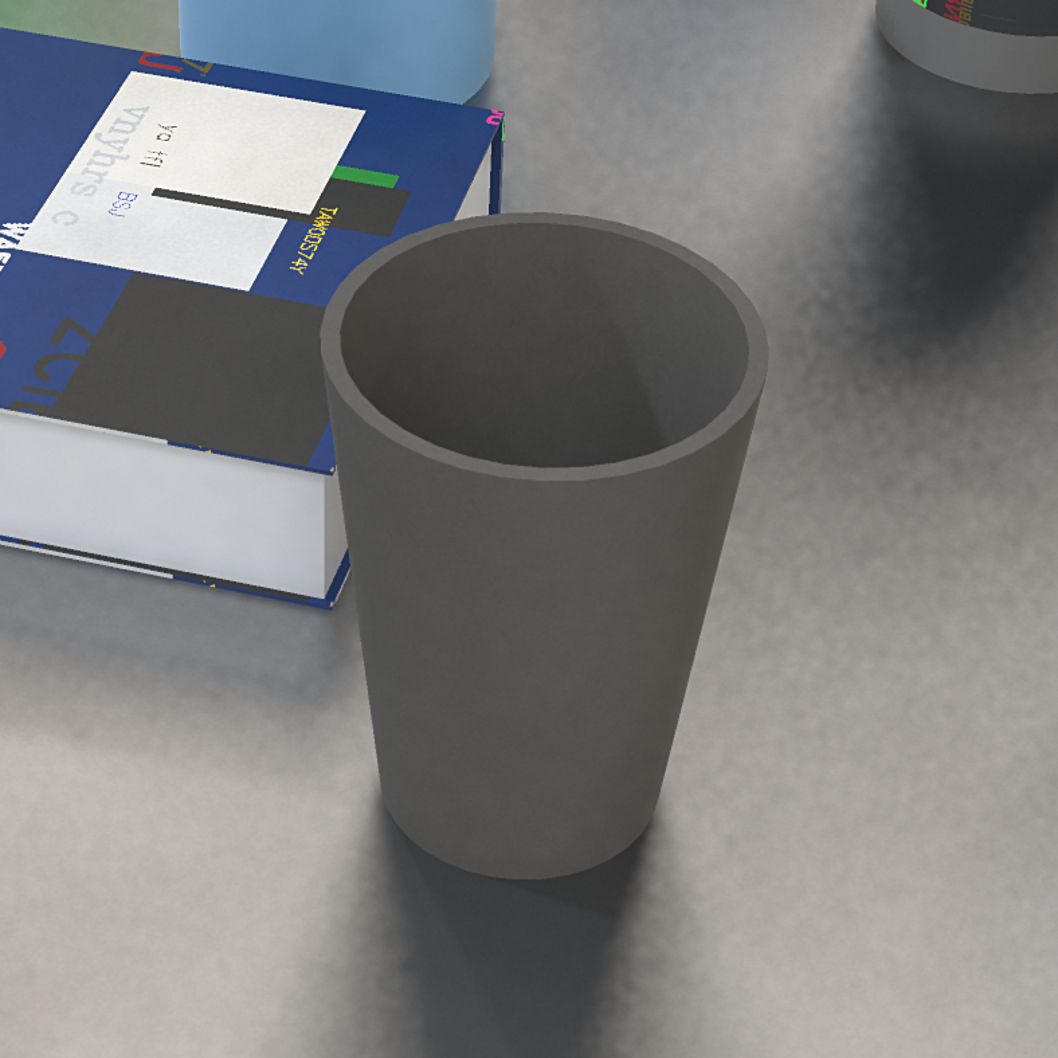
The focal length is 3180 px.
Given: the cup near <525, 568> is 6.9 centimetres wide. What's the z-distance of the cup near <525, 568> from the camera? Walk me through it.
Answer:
True size ≈ 6.9 cm (your figure)
Edge pixels: (341, 495), (711, 589)
Apparent size = sqrt((711 - 341)^2 + (589 - 495)^2) = 382 px
Depth = focal length * true size / apparent size = 3180 * 6.9 / 382 = 57.4 cm
